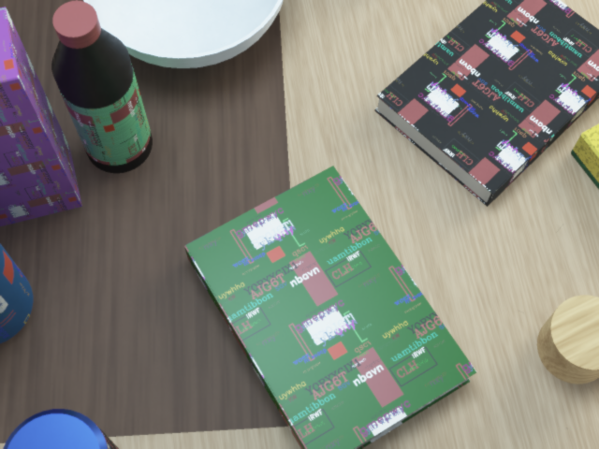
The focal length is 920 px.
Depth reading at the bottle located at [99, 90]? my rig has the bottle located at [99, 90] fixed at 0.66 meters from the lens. 0.66 meters
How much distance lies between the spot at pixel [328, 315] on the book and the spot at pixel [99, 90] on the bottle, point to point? 0.236 meters
